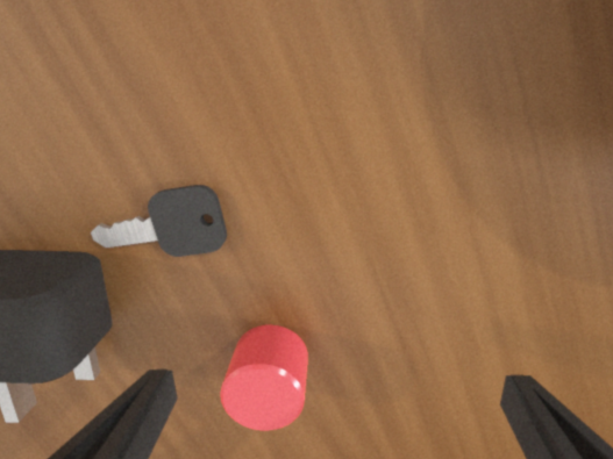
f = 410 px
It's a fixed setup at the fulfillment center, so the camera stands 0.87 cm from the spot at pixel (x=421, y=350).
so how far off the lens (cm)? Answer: That 0.87 cm doesn't fit this picture. I'd estimate 14 cm.
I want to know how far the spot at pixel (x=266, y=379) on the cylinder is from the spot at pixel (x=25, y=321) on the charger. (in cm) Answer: 6.4 cm
